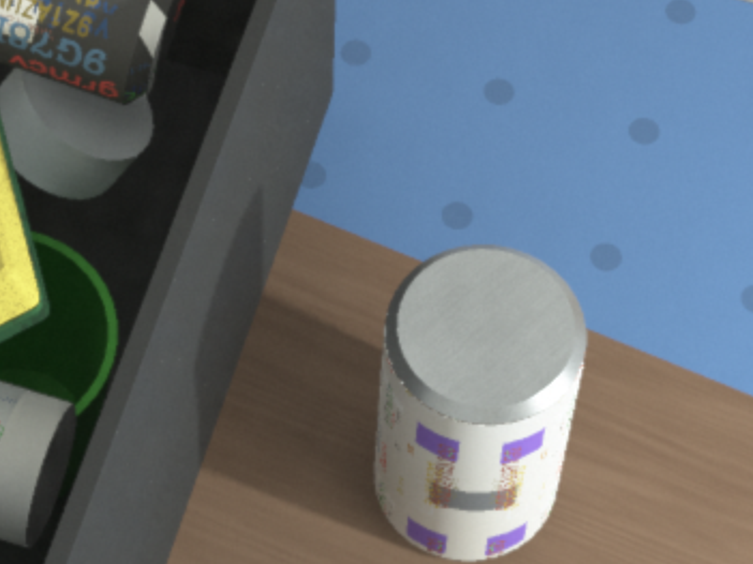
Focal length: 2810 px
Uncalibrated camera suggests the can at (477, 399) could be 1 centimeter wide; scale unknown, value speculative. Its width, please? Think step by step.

Distance ≈ 92.5 cm
Opposite edges: (381, 396), (572, 410)
Size in the image = √((572 - 381)² + (410 - 396)²) = 192 px
True size = distance · size in the image / focal length = 92.5 · 192 / 2810 = 6.3 cm
